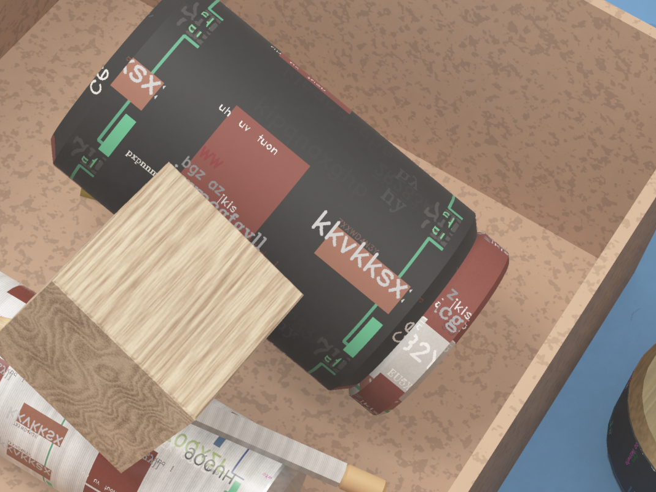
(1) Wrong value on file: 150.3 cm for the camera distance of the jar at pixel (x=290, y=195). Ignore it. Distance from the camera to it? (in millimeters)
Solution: 733 mm.
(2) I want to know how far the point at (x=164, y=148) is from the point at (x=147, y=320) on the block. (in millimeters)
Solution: 93 mm.
